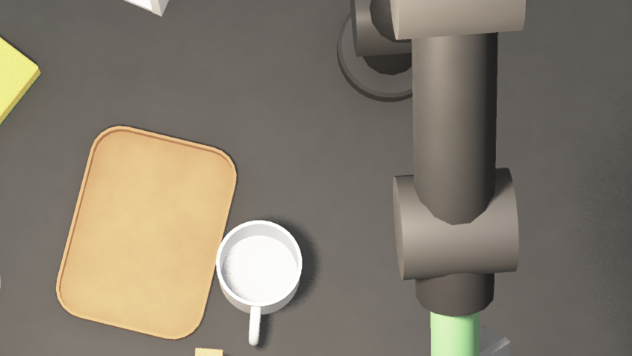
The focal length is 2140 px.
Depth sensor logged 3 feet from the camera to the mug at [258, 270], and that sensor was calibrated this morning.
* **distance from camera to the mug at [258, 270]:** 3 feet
